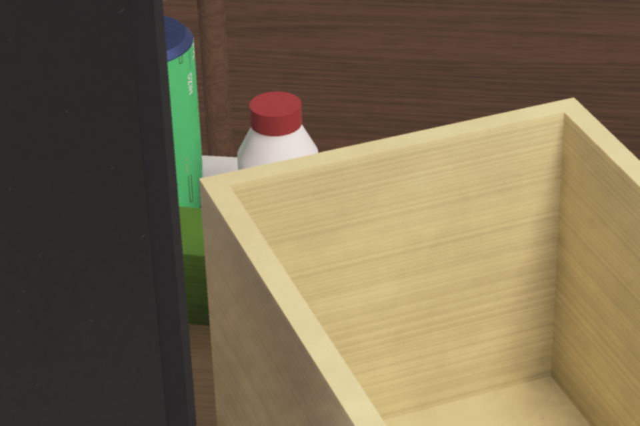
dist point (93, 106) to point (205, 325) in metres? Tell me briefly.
Just about 0.43 m.
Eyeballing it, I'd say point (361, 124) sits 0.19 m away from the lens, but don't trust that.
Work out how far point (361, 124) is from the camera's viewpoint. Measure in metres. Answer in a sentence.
It's about 2.5 m away.
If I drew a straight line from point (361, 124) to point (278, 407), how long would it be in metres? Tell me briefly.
About 1.68 m.
